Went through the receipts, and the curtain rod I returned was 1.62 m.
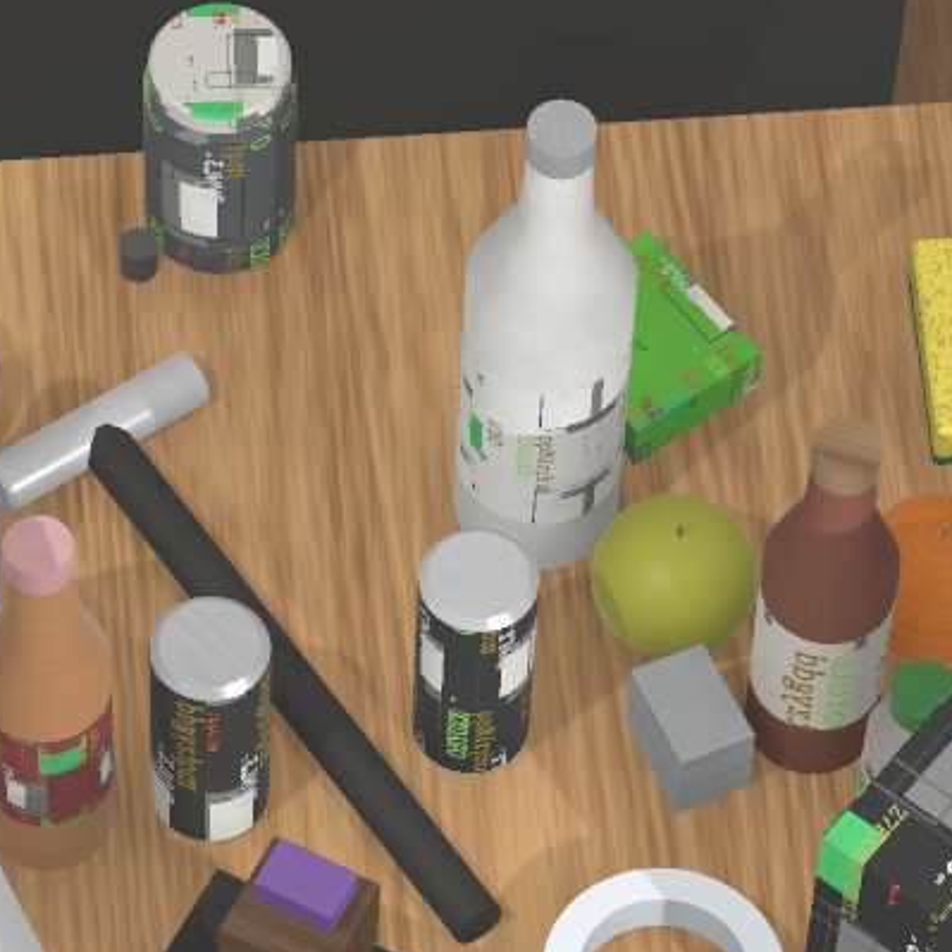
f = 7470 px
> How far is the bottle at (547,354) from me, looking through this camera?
Estimated at 3.28 m.
